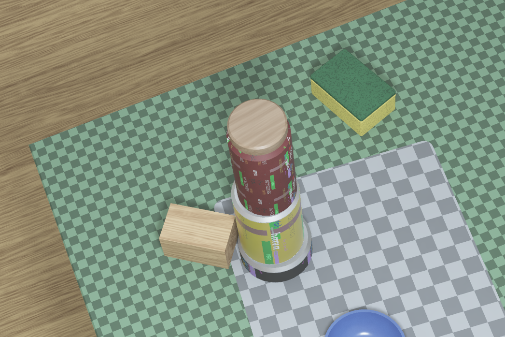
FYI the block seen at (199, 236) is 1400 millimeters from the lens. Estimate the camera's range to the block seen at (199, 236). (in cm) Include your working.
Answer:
Depth = 140.0 cm (your figure)
So the depth is 140.0 cm.
